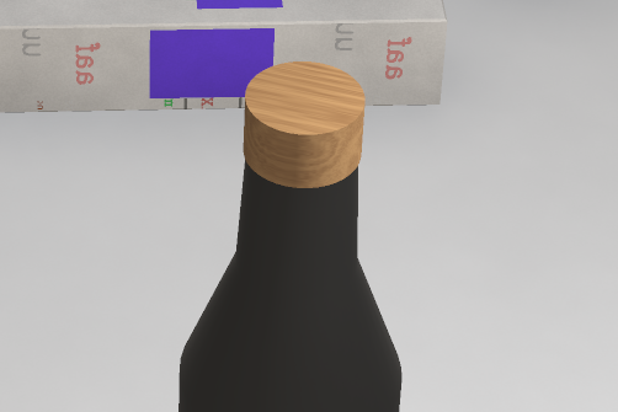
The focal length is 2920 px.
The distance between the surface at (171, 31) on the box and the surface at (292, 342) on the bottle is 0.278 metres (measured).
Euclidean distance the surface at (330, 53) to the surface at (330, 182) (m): 0.298
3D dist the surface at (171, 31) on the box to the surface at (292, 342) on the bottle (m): 0.278
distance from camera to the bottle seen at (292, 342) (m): 0.623
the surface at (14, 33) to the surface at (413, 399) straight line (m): 0.174
